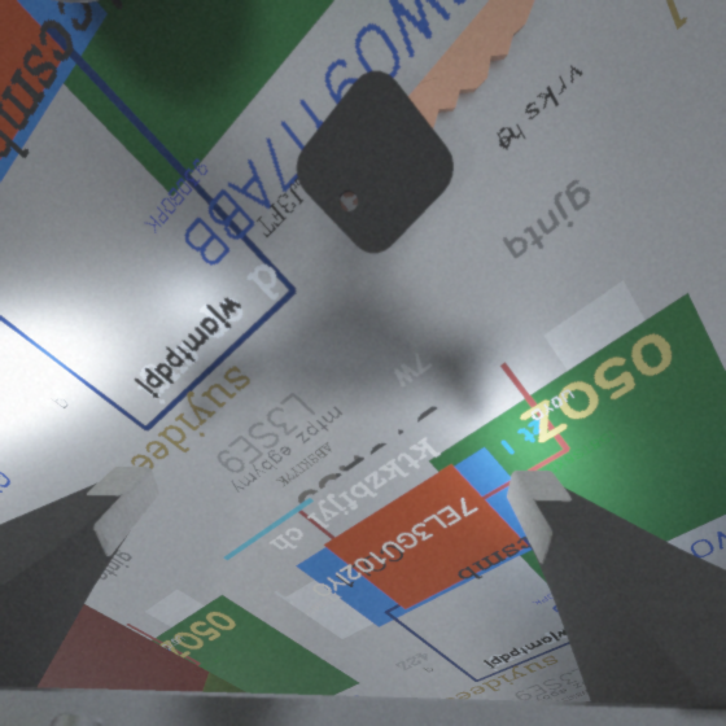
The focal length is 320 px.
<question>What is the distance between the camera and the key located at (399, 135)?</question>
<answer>6.4cm</answer>
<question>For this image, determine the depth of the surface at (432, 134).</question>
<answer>6.4cm</answer>
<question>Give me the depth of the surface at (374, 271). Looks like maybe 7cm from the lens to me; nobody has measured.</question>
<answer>7.7cm</answer>
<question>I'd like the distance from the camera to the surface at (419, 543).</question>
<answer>11.1cm</answer>
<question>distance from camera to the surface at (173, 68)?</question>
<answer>6.2cm</answer>
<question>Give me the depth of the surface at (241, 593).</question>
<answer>12.2cm</answer>
